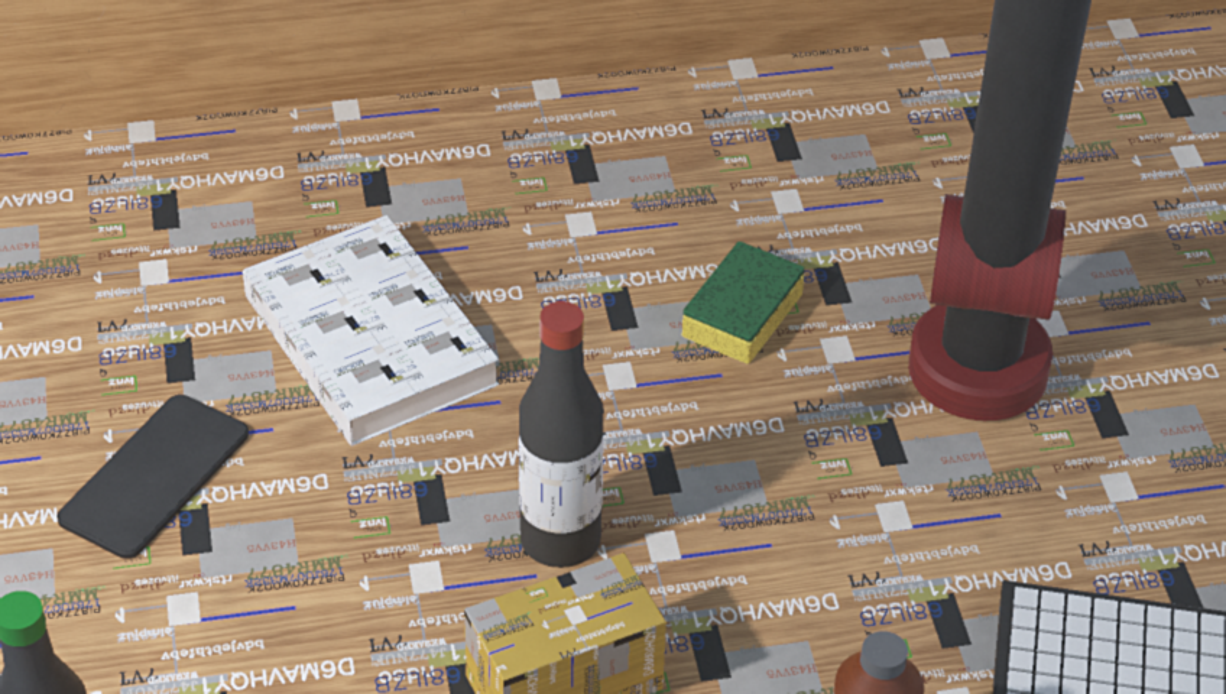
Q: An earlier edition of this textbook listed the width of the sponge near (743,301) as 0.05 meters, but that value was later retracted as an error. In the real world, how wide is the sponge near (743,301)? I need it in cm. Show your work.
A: Depth ≈ 207.7 cm
Endpoints: (710, 276), (775, 326)
Apparent size = √((775 − 710)² + (326 − 276)²) = 82 px
Focal length ≈ 2620 px
Real size = depth × apparent size ÷ focal length = 207.7 × 82 ÷ 2620 = 6.5 cm
